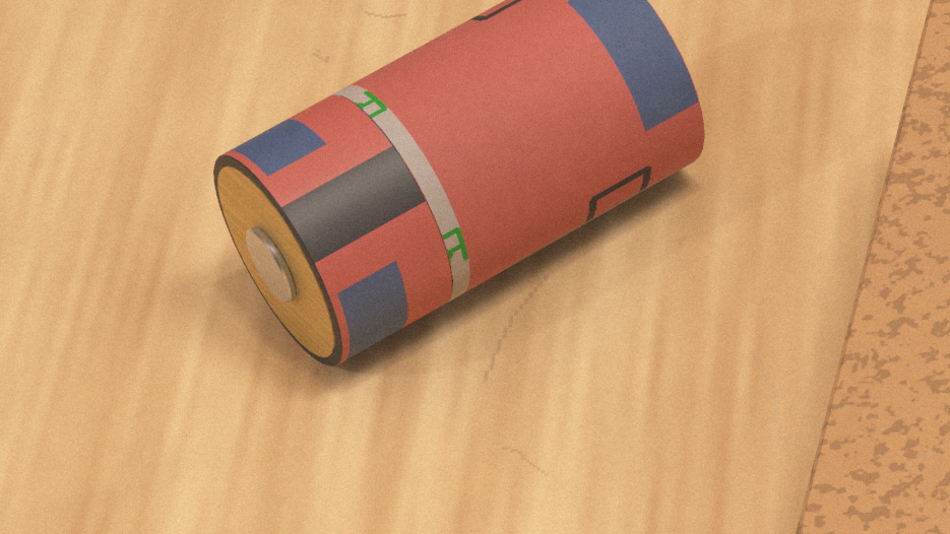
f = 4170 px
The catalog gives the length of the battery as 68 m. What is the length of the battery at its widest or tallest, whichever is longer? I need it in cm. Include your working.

68 m can't be right, so I'll go by the picture.
Distance from the camera ≈ 57.9 cm
Edges: (250, 275), (675, 43)
Size in pixels = √((675 - 250)² + (275 - 43)²) = 484 px
Real size = distance from the camera × size in pixels / focal length = 57.9 × 484 / 4170 = 6.7 cm
